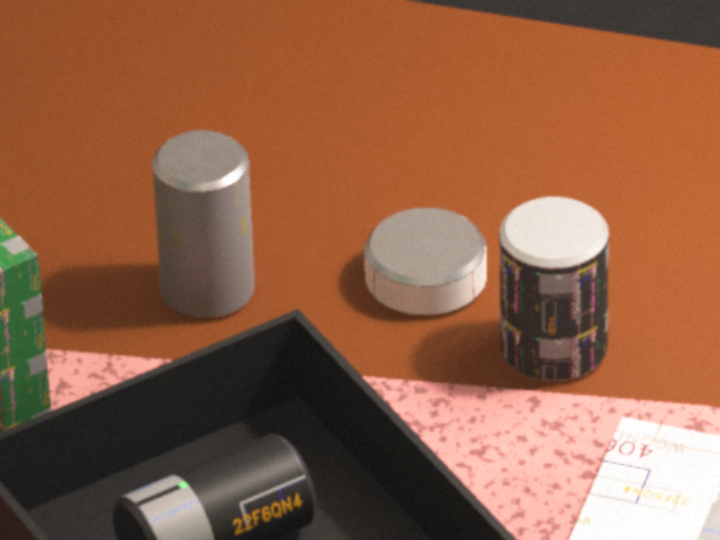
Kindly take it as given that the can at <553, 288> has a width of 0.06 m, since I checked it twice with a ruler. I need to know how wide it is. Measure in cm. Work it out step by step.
Actual size ≈ 6.0 cm (from the question)
No estimate is needed, so the answer is 6.0 cm.
